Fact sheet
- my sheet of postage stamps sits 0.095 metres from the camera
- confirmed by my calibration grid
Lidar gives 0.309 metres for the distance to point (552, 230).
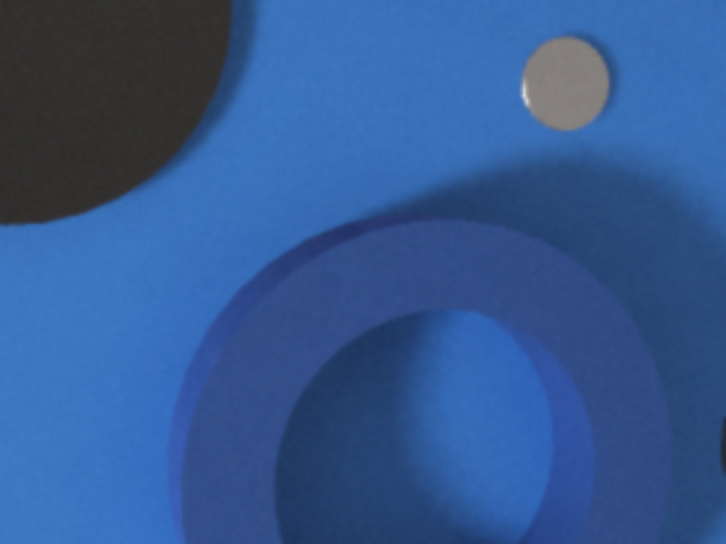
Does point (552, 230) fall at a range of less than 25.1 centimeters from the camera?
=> No.
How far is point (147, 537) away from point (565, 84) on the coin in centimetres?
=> 14 centimeters.
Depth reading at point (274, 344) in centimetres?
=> 27 centimeters.
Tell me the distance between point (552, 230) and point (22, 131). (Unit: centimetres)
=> 12.3 centimeters.
